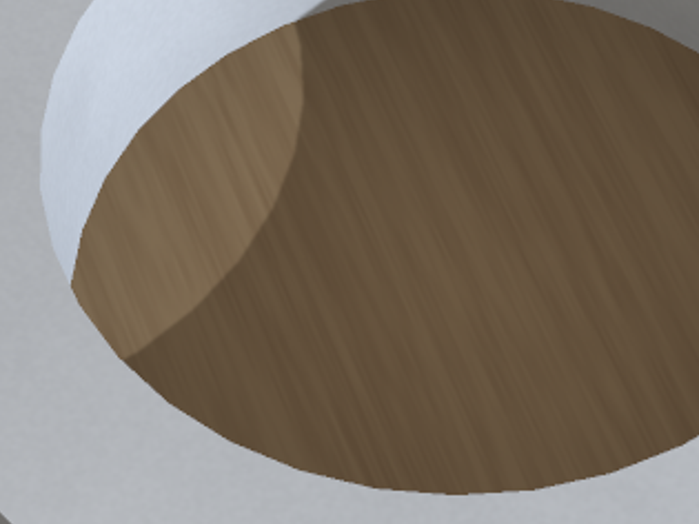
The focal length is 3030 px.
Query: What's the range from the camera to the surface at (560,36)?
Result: 12.2 inches
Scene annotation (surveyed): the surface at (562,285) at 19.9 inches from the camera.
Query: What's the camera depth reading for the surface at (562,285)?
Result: 19.9 inches
